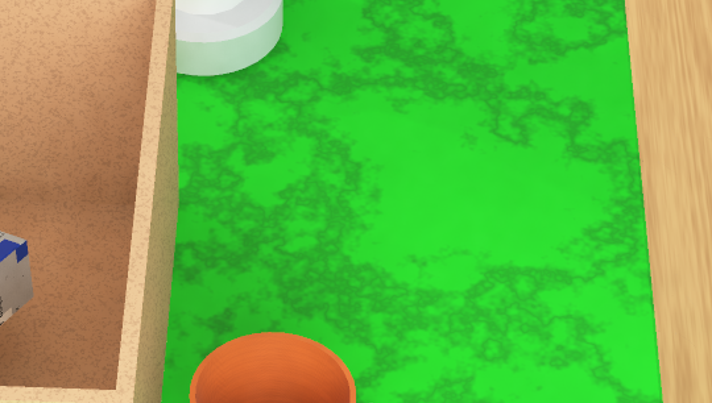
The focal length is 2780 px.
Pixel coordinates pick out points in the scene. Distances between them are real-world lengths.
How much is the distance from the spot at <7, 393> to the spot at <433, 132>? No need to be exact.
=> roughly 0.4 meters
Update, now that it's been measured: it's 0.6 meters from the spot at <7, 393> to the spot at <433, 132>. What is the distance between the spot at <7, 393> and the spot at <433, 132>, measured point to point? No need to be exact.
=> 0.6 meters, going by the figure you gave.
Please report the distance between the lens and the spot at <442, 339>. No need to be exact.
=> 2.1 meters from the camera.
